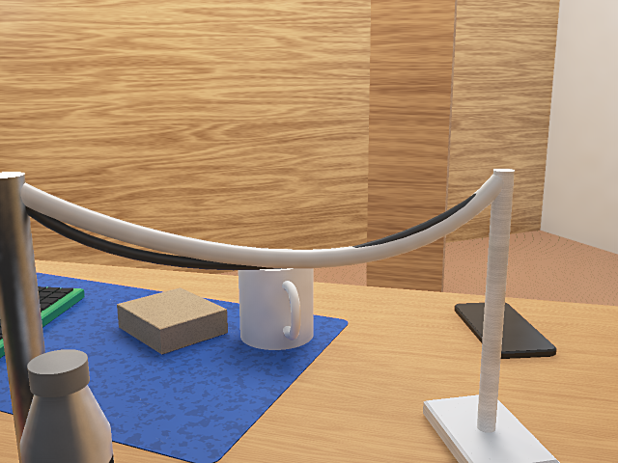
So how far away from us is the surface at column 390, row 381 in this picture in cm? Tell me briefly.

62.5 cm or so.

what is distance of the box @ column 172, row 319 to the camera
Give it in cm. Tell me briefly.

70 cm or so.

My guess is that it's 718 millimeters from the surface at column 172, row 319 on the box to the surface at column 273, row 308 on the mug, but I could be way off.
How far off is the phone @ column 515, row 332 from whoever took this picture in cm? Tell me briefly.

71.8 cm.

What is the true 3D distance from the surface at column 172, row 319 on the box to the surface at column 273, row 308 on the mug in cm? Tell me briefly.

~11.3 cm

